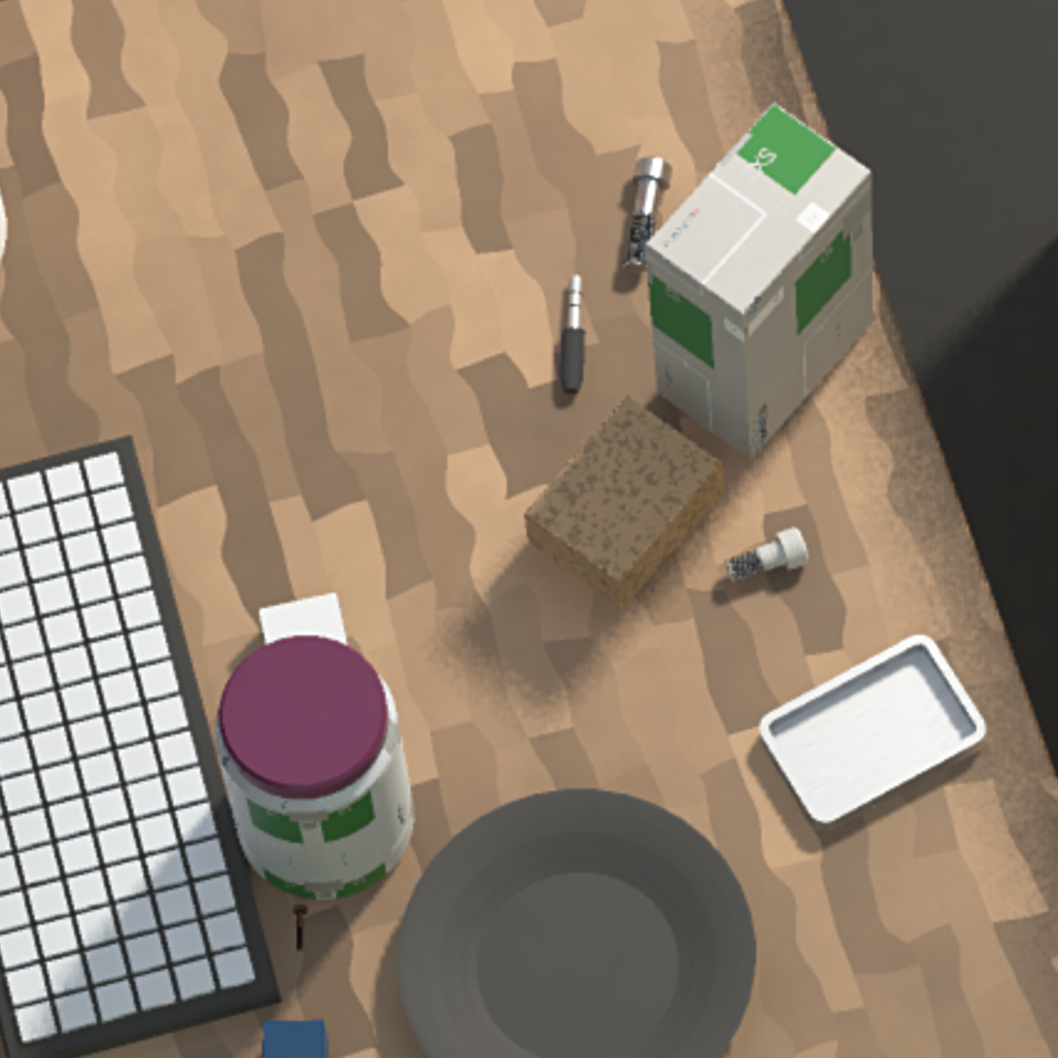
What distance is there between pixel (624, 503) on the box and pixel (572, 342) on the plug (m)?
Approx. 0.1 m.
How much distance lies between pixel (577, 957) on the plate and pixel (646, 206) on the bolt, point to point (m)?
Approx. 0.39 m.
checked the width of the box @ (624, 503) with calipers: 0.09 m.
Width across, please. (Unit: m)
0.09 m.
